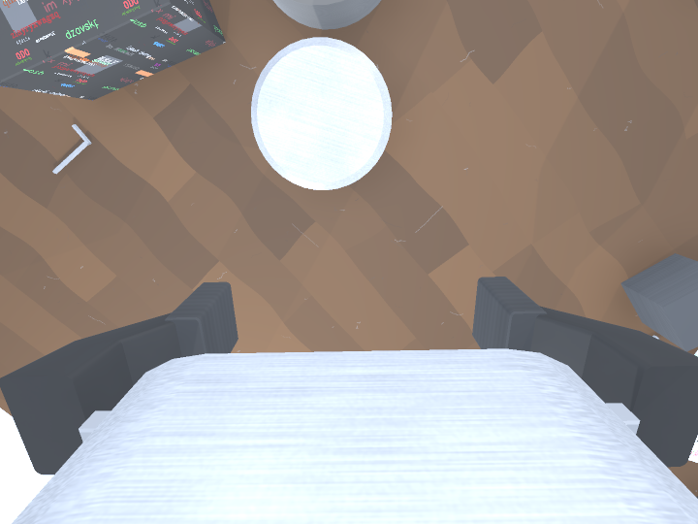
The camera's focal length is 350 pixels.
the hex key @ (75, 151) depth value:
28.8 centimeters
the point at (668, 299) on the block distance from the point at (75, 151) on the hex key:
47.9 centimeters
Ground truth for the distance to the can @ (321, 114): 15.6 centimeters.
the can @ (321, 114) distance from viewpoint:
15.6 centimeters
